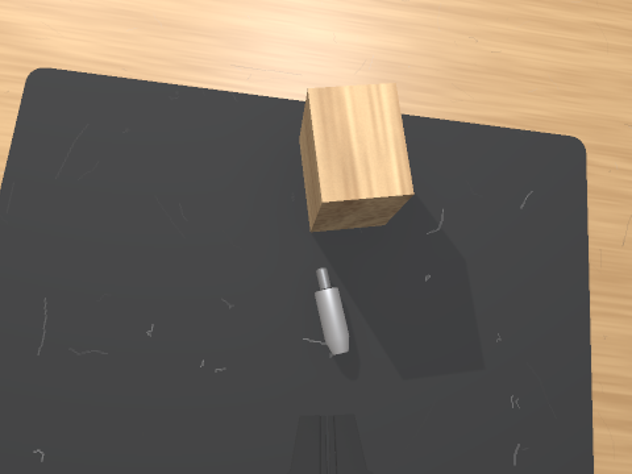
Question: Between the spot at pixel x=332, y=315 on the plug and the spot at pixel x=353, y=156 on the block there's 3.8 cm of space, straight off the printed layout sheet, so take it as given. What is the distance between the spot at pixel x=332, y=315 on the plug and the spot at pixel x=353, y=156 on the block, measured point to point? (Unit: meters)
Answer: 0.038 m

